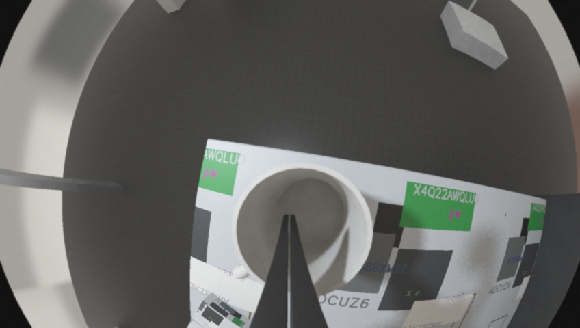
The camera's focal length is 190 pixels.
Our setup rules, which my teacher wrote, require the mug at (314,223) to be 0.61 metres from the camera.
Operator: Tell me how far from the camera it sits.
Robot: Around 0.202 metres.
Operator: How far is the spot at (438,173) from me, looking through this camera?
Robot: Around 0.894 metres.
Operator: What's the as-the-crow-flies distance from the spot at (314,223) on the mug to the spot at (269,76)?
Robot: Around 1.136 metres.
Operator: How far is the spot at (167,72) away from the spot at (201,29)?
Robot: Around 0.51 metres.
